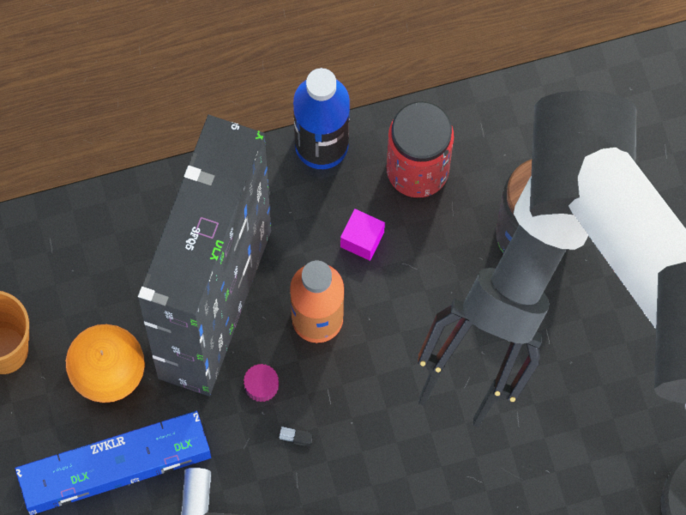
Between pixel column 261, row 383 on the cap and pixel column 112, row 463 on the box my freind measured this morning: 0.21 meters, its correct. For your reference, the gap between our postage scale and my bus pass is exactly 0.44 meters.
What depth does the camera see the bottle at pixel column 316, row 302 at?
3.17 meters
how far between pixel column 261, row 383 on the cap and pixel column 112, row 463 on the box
0.21 meters
